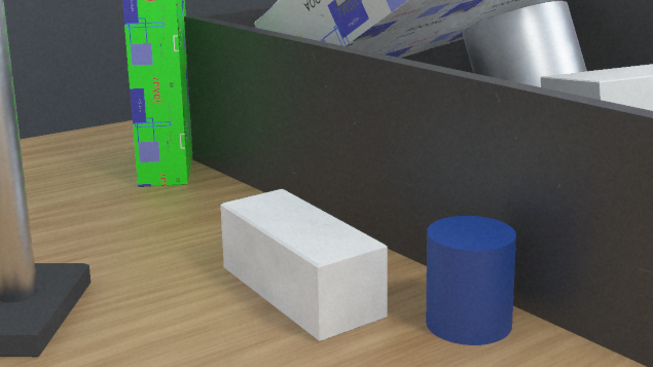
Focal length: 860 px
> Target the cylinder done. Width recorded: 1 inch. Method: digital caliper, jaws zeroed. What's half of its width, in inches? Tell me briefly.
That comes to 0.5 inches.
